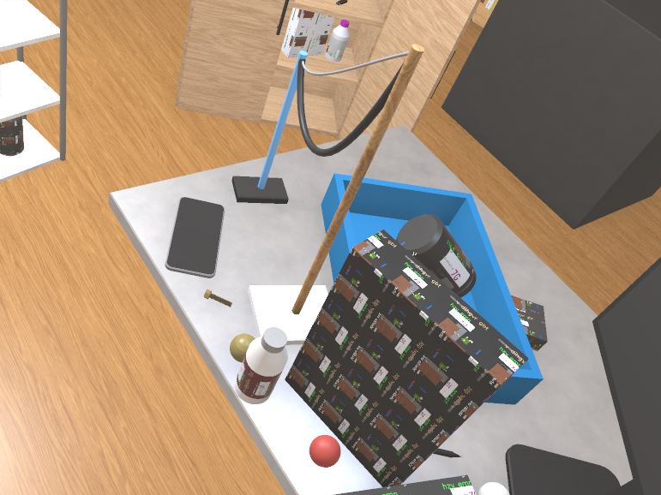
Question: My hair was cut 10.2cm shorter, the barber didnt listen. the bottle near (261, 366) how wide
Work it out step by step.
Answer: Depth ~ 78.8 cm
Opposite edges: (245, 357), (281, 373)
Apparent span = sqrt((281 - 245)**2 + (373 - 357)**2) = 39 px
Focal length ~ 640 px
True span = depth * apparent span / focal length = 78.8 * 39 / 640 = 4.8 cm
